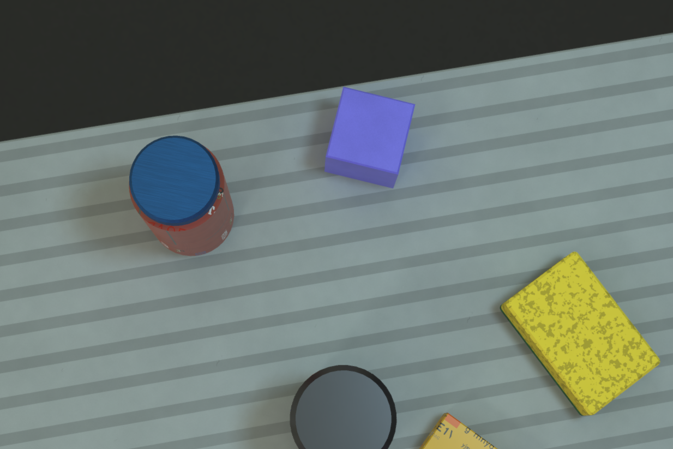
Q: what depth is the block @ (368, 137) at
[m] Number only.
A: 0.946
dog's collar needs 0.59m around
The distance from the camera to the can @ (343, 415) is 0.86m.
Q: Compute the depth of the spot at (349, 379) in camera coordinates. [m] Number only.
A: 0.864
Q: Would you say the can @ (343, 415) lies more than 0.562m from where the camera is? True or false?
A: true
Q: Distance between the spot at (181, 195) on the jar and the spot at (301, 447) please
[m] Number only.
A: 0.192
